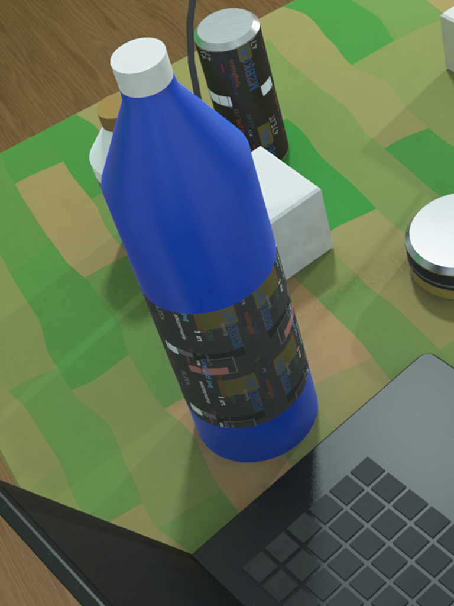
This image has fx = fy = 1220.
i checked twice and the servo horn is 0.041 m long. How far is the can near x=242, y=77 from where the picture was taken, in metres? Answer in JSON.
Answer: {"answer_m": 0.954}
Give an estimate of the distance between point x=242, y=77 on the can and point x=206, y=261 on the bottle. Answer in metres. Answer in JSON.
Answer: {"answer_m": 0.307}
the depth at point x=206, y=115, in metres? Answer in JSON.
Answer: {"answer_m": 0.664}
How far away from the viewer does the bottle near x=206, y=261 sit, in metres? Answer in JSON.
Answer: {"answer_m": 0.689}
